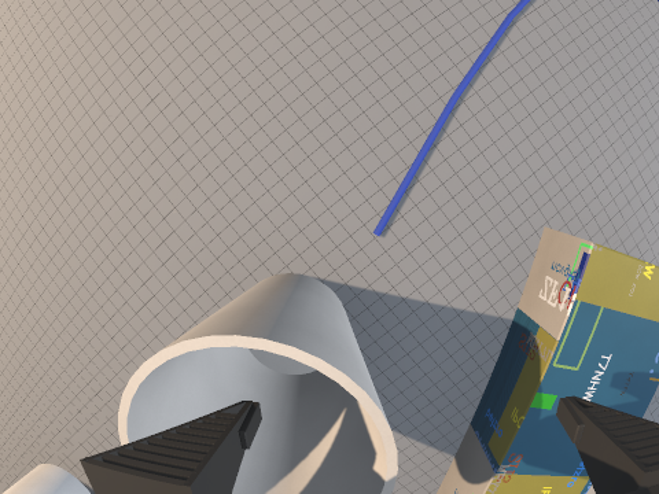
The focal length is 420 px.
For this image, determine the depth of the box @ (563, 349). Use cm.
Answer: 15.7
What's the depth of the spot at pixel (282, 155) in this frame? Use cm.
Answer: 19.3
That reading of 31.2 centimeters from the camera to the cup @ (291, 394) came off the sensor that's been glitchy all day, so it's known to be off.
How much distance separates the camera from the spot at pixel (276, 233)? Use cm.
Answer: 20
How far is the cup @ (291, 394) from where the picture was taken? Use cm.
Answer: 19.3
